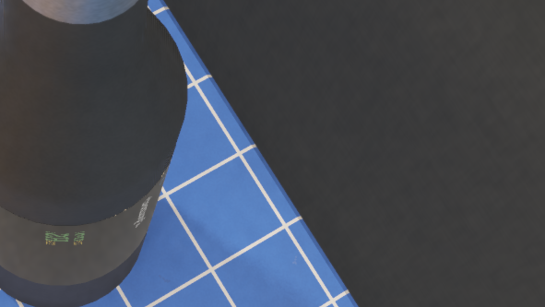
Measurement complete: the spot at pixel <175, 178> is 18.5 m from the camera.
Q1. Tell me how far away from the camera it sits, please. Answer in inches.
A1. Roughly 18.5 in. The 18.5 m figure must have the wrong number or unit.

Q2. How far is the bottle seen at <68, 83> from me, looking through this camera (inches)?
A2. 11.1 in

